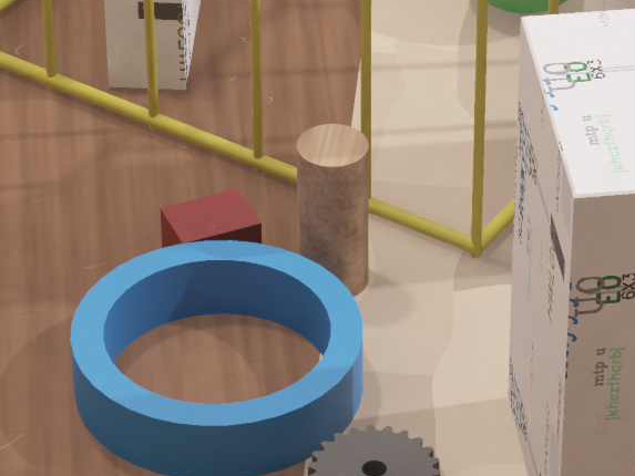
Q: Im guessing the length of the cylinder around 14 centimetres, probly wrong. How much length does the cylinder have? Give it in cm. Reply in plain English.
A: The overall length of the cylinder works out to 5.3 centimetres.
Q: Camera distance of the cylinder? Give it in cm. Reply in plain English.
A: In camera coordinates, the cylinder has a depth of 120.6 centimetres.
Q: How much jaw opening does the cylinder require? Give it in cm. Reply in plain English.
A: Width-wise, the cylinder comes in at 2.4 centimetres.
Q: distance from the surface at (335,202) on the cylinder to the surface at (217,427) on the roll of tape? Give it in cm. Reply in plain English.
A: In the real scene, the surface at (335,202) on the cylinder and the surface at (217,427) on the roll of tape are separated by 10.3 centimetres, point to point.
